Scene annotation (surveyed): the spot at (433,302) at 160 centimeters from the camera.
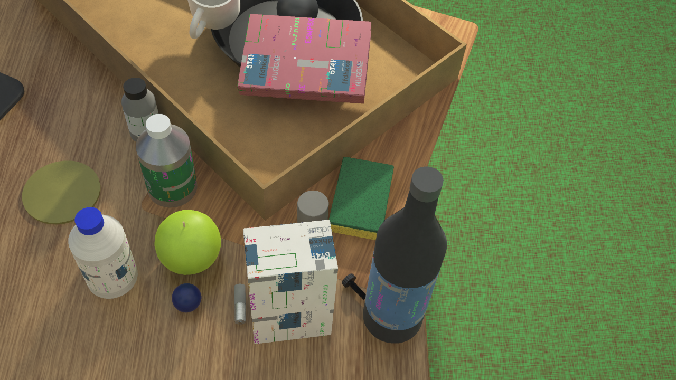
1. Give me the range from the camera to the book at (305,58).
93.8 centimeters
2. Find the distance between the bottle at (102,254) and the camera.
74.8 centimeters
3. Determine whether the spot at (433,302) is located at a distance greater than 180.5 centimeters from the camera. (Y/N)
N
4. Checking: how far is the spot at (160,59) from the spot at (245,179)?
26.3 centimeters
